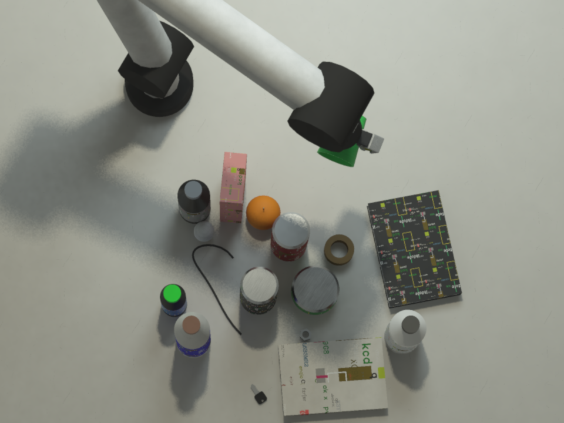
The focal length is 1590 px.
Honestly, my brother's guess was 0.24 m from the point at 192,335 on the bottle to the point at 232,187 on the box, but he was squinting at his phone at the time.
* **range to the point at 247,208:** 2.84 m
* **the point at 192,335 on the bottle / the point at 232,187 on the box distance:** 0.27 m
